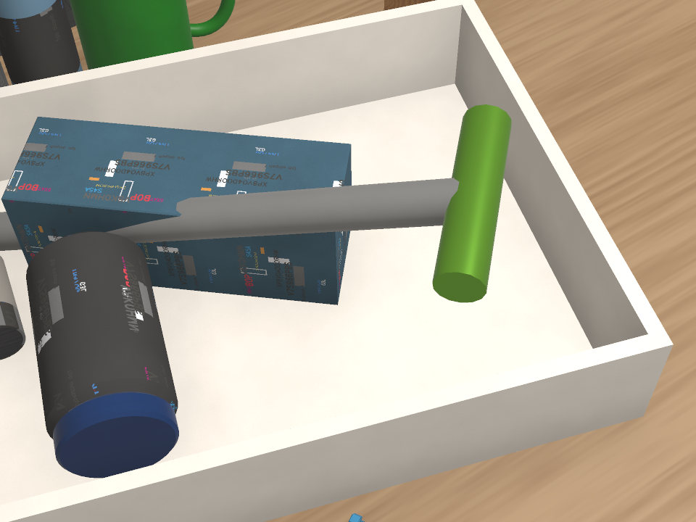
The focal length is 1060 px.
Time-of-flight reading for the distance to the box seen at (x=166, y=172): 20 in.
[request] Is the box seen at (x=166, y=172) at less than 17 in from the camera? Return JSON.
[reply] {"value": false}
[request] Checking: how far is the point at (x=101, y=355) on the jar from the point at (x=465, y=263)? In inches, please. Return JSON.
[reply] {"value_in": 6}
